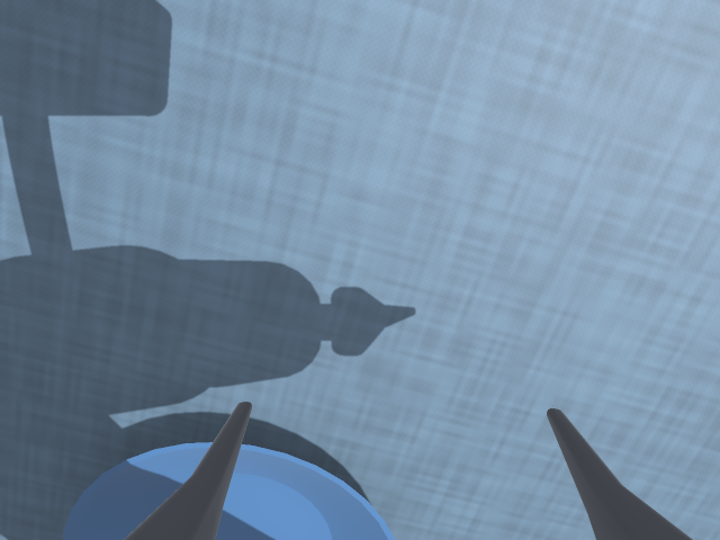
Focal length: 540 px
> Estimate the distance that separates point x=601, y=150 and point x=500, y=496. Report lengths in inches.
6.9
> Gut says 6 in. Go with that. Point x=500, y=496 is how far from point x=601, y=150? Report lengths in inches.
6.9
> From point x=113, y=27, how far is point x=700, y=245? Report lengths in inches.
9.5
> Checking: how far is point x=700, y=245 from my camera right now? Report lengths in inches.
8.7
